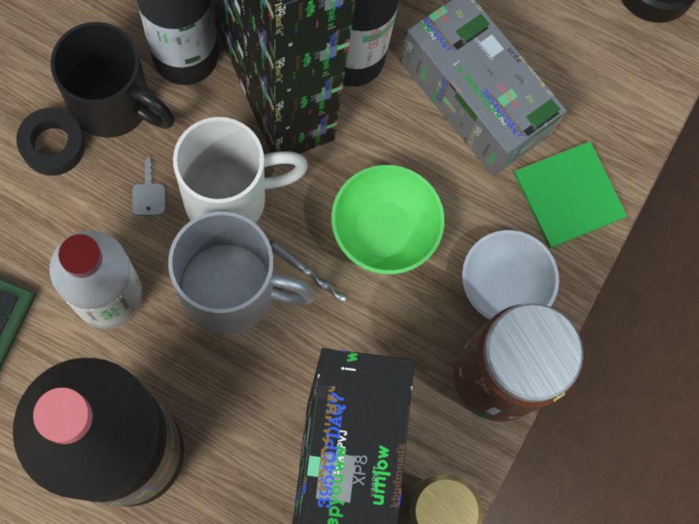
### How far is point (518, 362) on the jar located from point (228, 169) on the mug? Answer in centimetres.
32.2

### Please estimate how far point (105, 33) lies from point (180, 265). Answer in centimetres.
20.6

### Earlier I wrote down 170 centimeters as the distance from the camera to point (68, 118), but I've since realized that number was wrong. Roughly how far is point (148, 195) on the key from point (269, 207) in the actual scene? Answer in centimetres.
10.5

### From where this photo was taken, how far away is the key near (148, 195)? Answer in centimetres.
96.7

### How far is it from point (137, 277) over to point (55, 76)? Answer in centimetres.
17.7

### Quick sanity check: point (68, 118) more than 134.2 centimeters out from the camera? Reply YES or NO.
NO.

